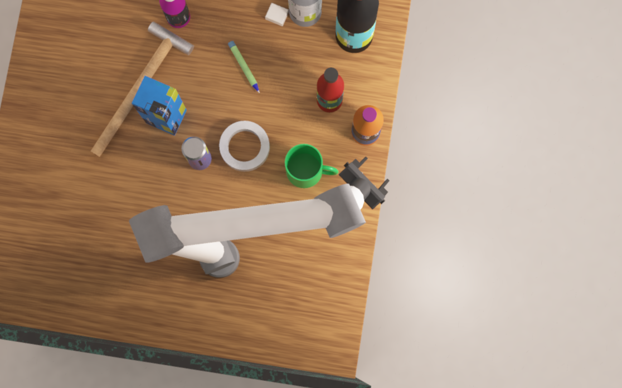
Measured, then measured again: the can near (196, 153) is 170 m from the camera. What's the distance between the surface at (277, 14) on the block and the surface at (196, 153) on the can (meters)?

Around 0.4 m

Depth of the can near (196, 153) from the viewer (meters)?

About 2.34 m, going by the photo. Is 170 m a typo?

